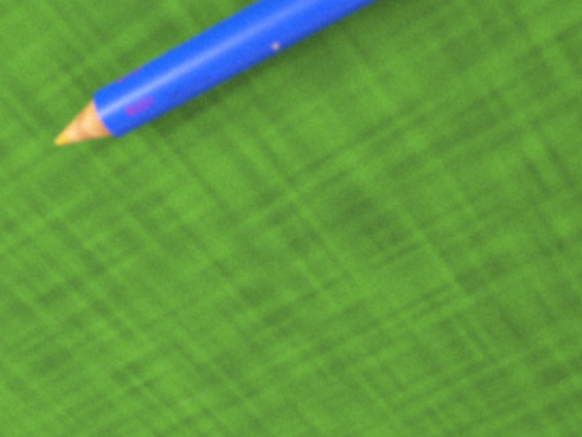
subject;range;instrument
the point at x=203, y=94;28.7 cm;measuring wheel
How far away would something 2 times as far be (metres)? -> 0.574 metres.
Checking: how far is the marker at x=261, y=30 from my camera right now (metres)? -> 0.262 metres.
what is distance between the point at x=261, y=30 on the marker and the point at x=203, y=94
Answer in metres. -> 0.033 metres.
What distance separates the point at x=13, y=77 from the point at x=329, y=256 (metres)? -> 0.11 metres.
